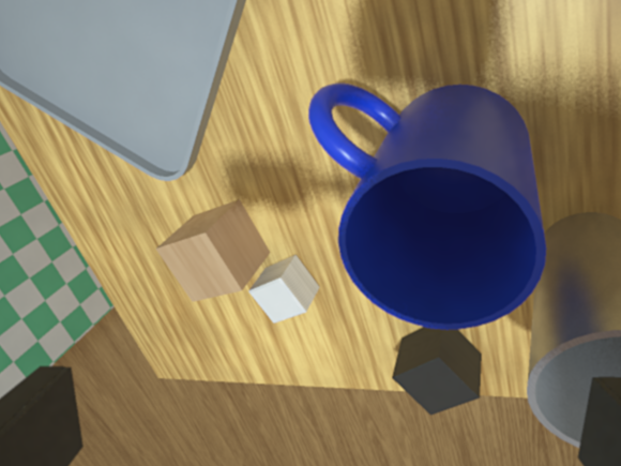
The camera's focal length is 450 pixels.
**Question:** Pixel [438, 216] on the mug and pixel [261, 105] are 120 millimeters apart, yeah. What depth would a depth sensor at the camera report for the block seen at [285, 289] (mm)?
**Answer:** 293 millimeters.

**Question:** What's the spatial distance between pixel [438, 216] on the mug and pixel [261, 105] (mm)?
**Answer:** It's 120 millimeters.

